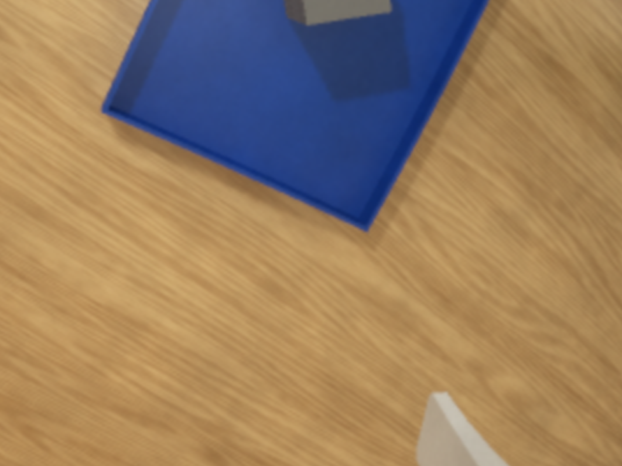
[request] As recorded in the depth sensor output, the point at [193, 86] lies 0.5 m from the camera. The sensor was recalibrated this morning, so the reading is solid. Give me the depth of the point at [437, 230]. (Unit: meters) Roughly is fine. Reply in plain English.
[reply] The distance between the lens and the point at [437, 230] is 0.59 m.
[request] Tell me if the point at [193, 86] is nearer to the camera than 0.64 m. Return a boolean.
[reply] true
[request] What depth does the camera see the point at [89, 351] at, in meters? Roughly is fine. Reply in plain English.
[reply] Along the camera's viewing axis, the point at [89, 351] is 0.56 m out.
